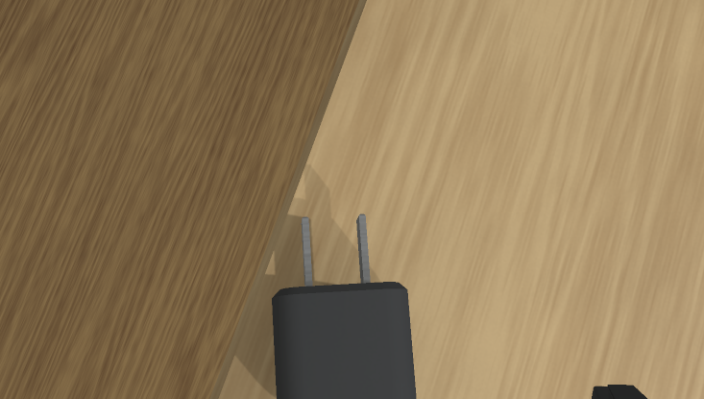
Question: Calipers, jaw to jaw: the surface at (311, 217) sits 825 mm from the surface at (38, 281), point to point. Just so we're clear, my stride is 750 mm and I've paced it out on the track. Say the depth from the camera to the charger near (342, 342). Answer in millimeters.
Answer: 200

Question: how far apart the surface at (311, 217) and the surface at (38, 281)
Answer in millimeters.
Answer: 825

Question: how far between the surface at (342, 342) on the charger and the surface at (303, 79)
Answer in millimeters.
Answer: 878

